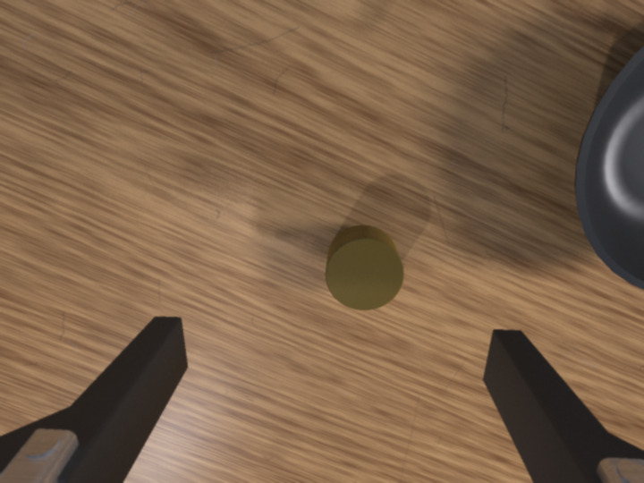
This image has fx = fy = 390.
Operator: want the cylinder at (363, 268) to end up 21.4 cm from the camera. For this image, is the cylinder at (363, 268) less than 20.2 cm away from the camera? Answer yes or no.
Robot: yes
